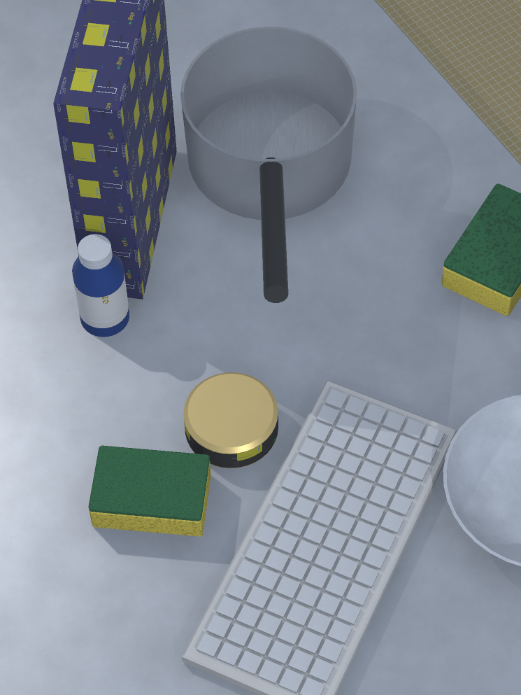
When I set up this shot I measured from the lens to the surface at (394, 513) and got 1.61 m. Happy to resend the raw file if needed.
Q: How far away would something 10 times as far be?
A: It works out to 16.1 m.
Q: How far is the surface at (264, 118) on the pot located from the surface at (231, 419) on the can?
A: The direct distance between the surface at (264, 118) on the pot and the surface at (231, 419) on the can works out to 0.38 m.
